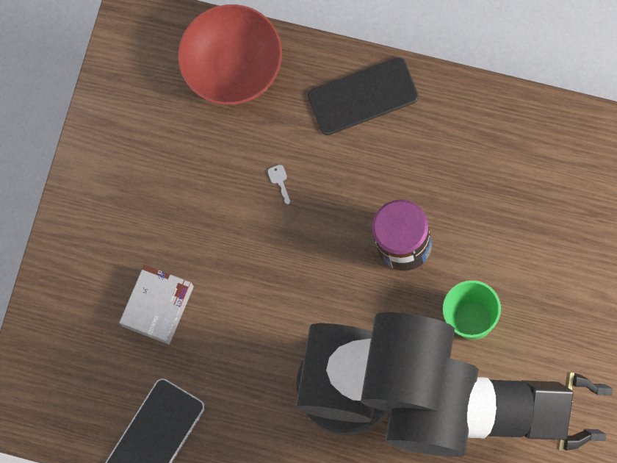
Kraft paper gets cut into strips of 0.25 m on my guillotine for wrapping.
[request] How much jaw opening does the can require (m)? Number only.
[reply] 0.07
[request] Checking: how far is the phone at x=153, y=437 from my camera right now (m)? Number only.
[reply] 3.2
